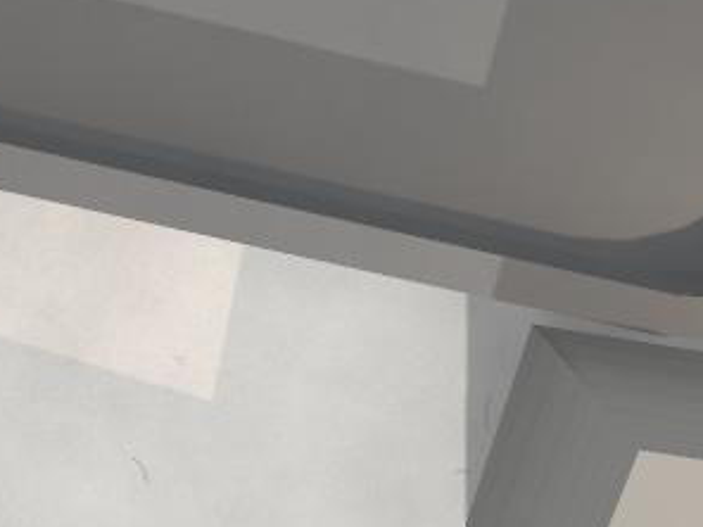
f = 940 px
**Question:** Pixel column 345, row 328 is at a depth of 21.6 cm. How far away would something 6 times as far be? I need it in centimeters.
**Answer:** 129.6 cm.

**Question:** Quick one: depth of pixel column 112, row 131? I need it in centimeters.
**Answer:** 18.9 cm.

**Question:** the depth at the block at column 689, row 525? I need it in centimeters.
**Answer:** 17.8 cm.

